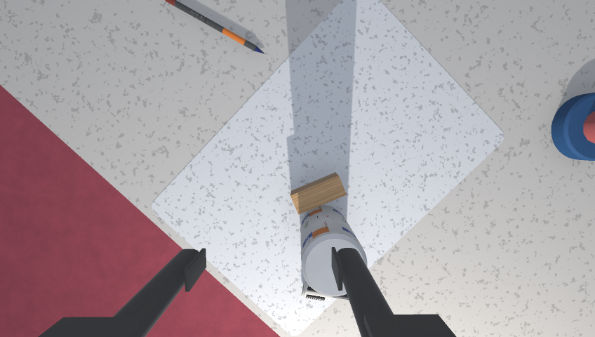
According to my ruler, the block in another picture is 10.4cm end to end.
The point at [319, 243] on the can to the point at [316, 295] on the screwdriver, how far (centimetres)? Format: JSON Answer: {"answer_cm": 15.4}
